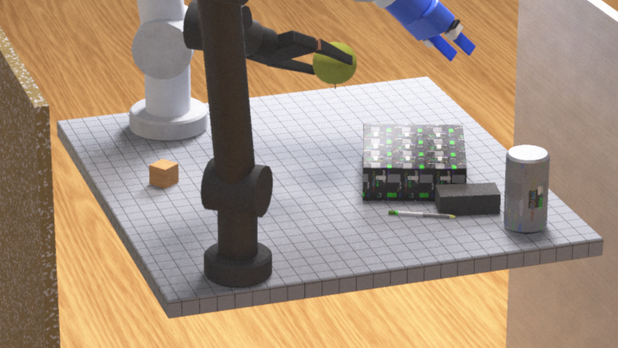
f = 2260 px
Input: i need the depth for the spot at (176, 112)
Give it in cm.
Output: Close to 379 cm.
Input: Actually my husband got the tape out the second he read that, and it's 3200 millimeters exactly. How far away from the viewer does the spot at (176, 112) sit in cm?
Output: It's 320 cm.
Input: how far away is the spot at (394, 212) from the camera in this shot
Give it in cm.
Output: The depth is 296 cm.
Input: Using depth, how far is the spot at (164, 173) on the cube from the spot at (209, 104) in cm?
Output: It comes to 37 cm.
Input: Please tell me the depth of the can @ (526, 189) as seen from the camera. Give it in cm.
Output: 288 cm.
